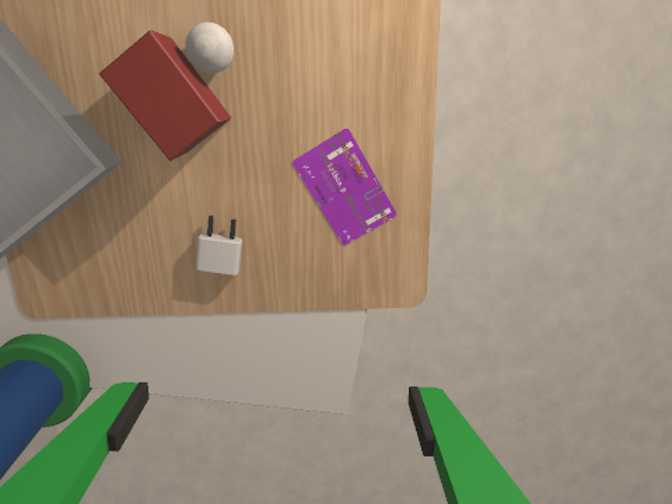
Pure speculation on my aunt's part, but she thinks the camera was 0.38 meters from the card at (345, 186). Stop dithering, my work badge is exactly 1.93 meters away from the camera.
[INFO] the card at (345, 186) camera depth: 0.408 meters
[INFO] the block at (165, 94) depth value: 0.328 meters
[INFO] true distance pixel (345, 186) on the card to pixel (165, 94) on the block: 0.157 meters
